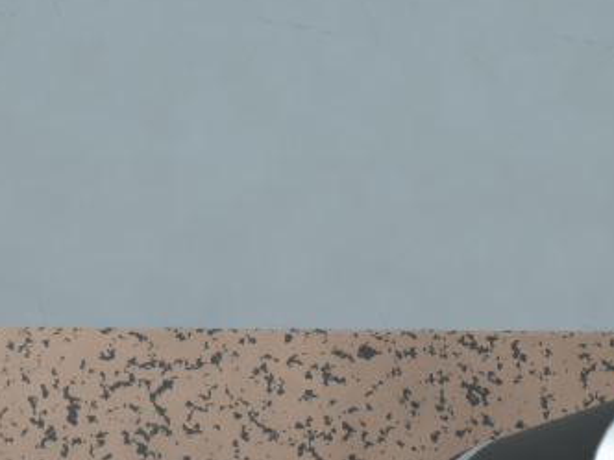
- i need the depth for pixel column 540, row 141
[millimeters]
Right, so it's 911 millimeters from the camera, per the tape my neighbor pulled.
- 911 mm
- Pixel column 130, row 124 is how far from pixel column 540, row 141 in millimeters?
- 355 mm
